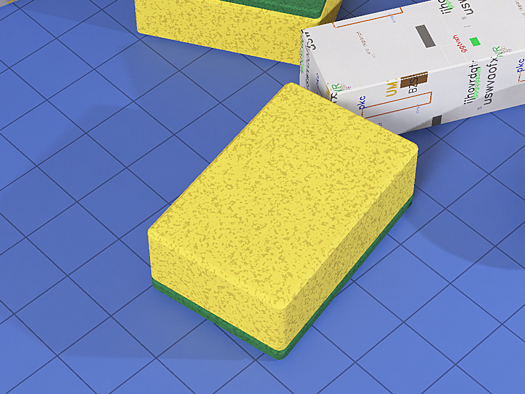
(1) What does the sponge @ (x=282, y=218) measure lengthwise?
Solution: Roughly 11.2 cm
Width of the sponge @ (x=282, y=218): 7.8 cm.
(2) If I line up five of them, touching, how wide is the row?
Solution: 39 cm
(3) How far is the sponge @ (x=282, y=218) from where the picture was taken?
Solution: Roughly 66.4 cm
